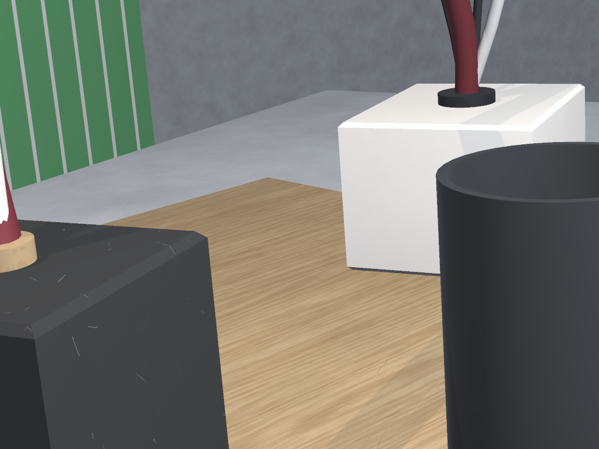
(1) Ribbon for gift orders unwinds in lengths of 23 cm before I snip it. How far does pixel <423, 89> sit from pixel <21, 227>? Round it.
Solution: 34 cm
